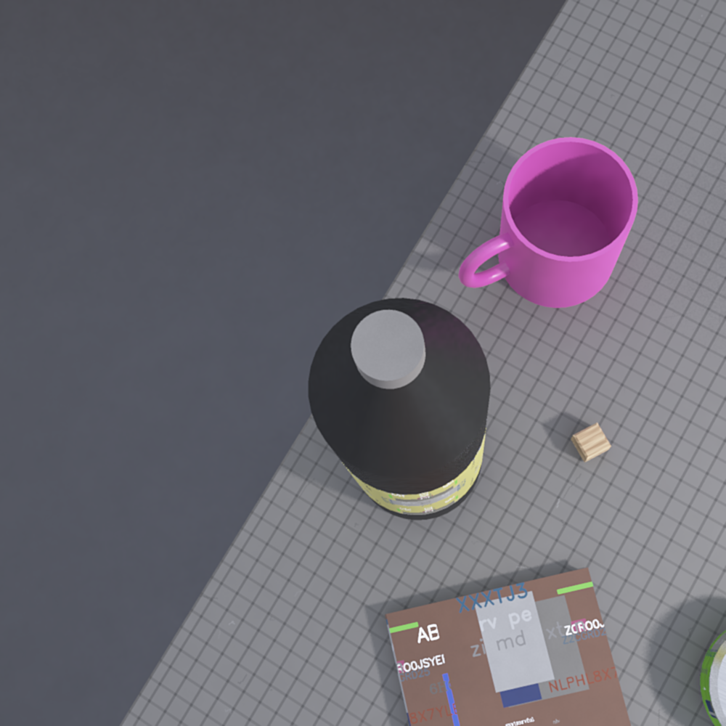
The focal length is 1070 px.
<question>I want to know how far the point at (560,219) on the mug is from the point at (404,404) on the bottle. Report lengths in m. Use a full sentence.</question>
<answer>The point at (560,219) on the mug and the point at (404,404) on the bottle are 0.347 m apart.</answer>
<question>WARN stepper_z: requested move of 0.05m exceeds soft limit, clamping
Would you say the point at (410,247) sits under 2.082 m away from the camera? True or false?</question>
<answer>True.</answer>
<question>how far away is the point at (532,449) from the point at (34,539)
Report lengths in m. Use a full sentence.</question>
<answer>A straight line from the point at (34,539) to the point at (532,449) would be 1.095 m long.</answer>
